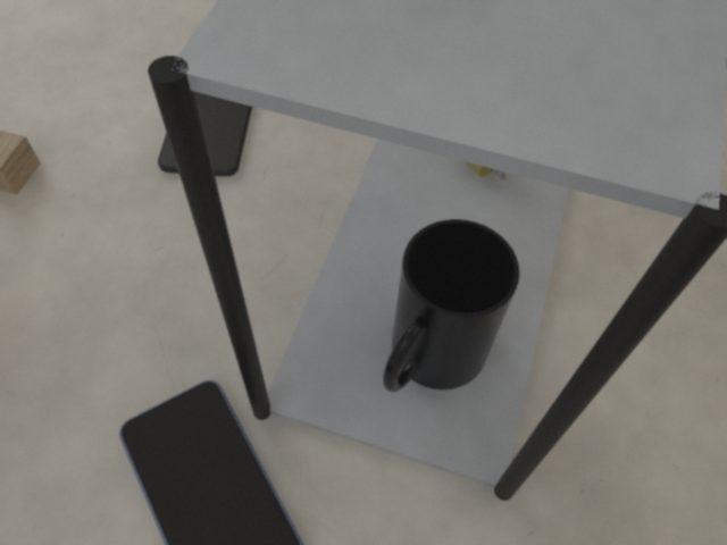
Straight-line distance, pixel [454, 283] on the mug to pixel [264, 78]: 30.7 cm.
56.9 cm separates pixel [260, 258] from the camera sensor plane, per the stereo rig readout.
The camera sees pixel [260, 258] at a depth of 56.9 cm.
